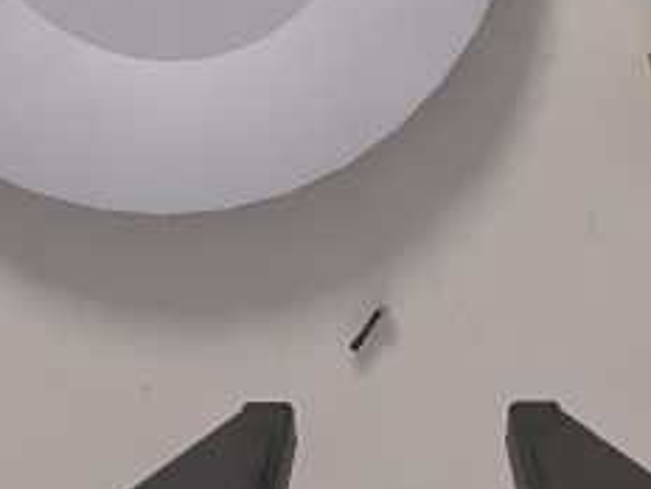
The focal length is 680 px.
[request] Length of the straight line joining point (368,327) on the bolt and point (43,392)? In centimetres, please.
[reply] Straight line: 9.4 cm.
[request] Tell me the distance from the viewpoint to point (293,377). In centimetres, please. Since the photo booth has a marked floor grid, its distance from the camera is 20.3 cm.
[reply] That's 20.3 cm.
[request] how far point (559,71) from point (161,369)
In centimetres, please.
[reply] 14.5 cm
